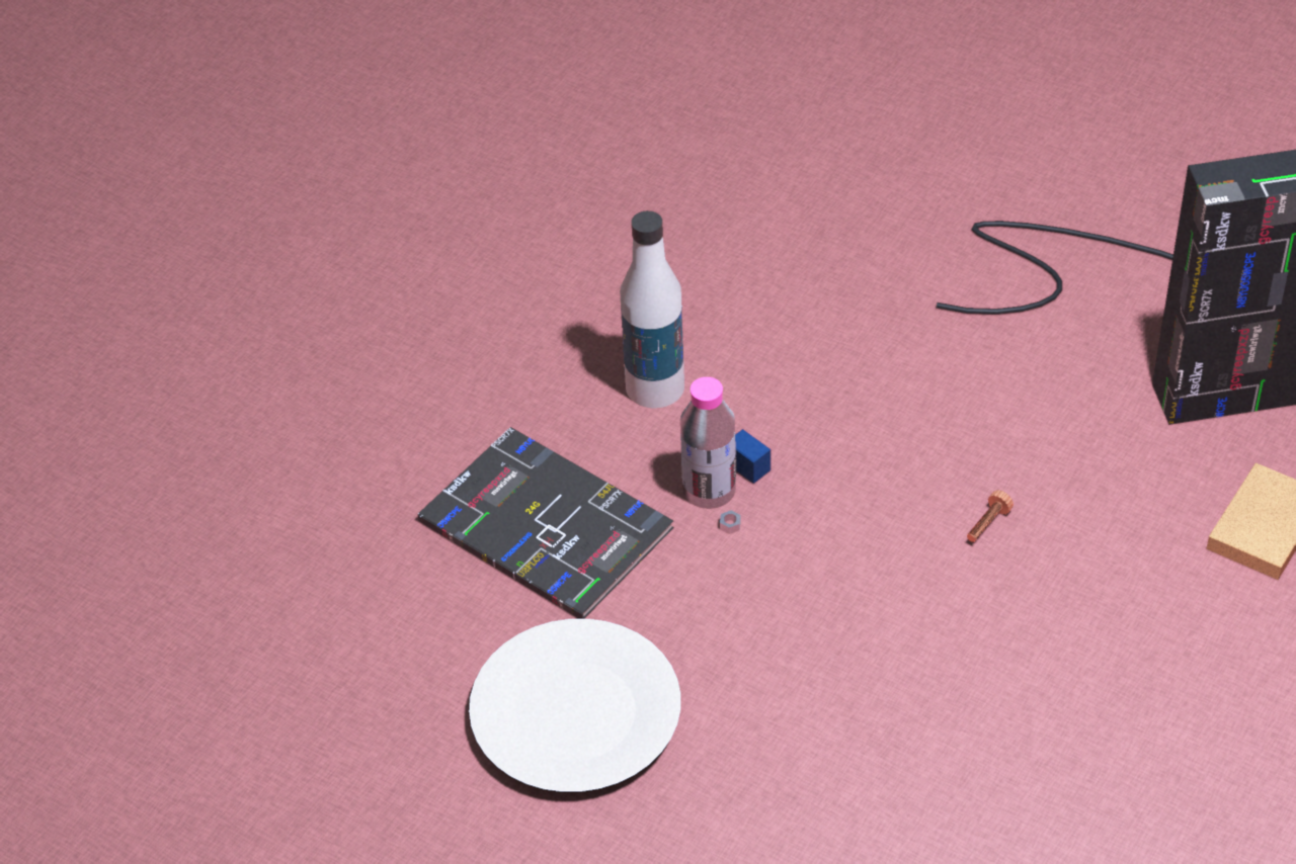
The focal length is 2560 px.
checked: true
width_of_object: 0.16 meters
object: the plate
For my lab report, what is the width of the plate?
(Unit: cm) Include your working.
True span = 16.0 cm (from the question)
Answer: 16.0 cm
